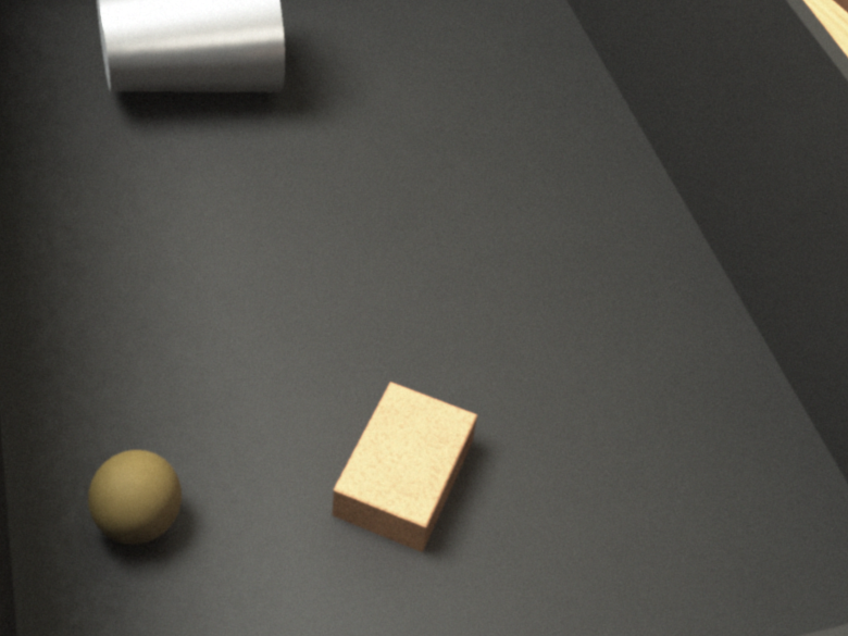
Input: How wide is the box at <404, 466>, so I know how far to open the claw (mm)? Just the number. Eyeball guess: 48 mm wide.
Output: 46
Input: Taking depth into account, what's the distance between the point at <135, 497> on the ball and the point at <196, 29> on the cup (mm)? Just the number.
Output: 283
